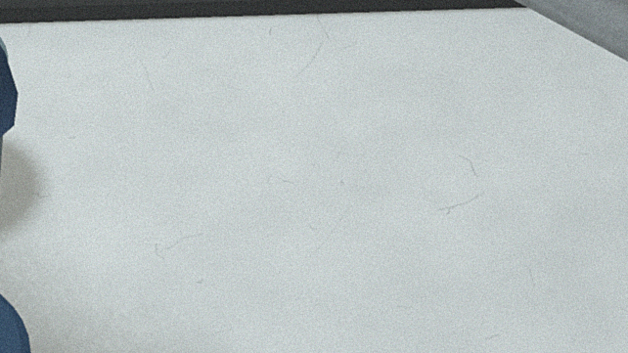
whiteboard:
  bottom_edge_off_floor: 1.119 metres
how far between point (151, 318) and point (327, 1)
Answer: about 0.232 metres
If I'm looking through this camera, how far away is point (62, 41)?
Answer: about 0.947 metres
